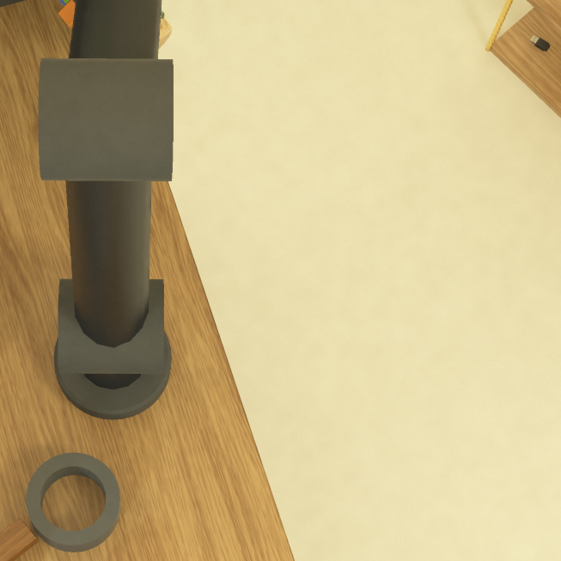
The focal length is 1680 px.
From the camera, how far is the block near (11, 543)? 1.95 meters
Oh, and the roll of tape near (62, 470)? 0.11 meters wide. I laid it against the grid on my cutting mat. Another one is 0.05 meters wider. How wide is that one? 0.16 meters
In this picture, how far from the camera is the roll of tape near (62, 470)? 2 meters
